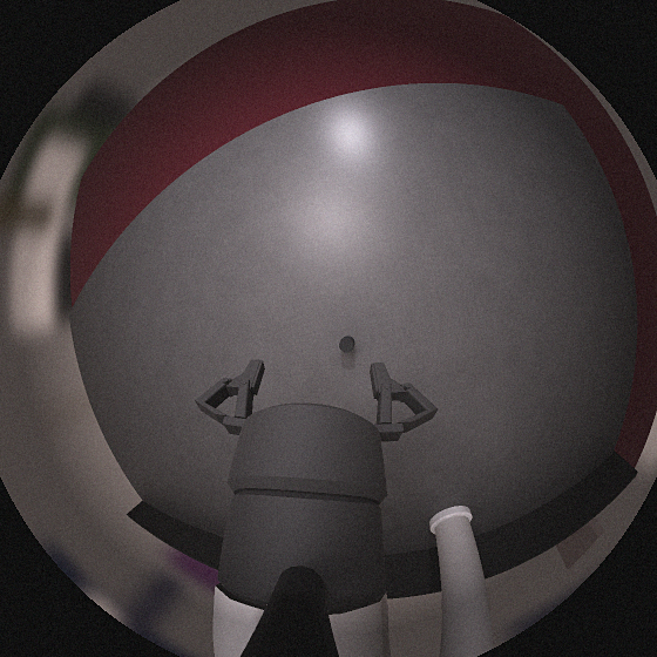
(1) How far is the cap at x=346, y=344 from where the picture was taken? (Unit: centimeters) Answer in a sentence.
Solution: Measured from the camera, the cap at x=346, y=344 is 27.3 cm away.
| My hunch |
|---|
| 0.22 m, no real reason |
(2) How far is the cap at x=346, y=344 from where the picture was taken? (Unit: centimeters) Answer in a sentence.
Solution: In camera coordinates, the cap at x=346, y=344 has a depth of 27.3 cm.
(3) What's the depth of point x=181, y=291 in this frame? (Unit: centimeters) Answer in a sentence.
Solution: In camera coordinates, point x=181, y=291 has a depth of 33.5 cm.
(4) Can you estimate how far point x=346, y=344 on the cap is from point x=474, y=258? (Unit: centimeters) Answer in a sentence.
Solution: A straight line from point x=346, y=344 on the cap to point x=474, y=258 would be 20.5 cm long.
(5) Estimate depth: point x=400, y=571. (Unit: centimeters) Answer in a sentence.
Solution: Relative to the camera, point x=400, y=571 sits at a depth of 27.5 cm.
